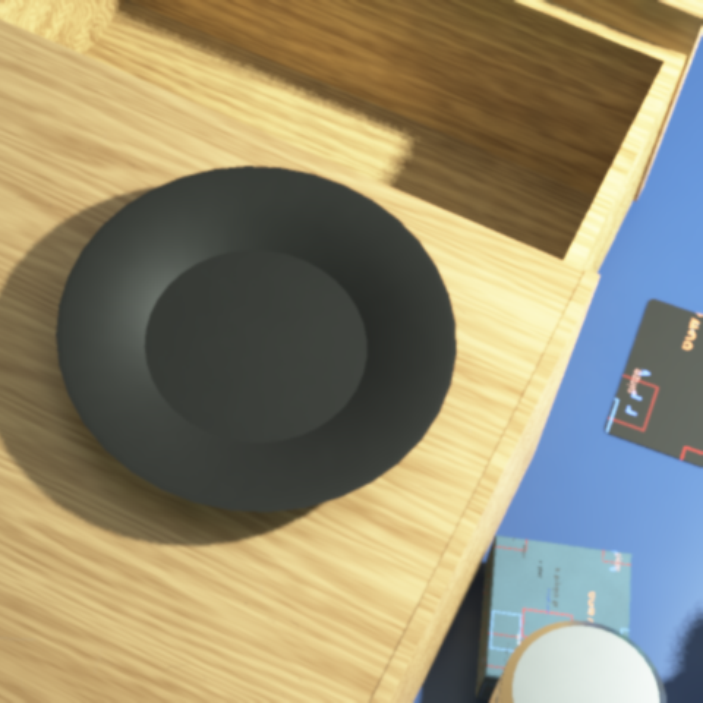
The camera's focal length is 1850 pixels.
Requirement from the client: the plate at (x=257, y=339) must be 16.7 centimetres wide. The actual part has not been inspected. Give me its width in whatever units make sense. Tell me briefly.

I'd put it at 16 centimetres.

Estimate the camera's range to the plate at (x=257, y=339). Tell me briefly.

Approximately 75.1 centimetres.

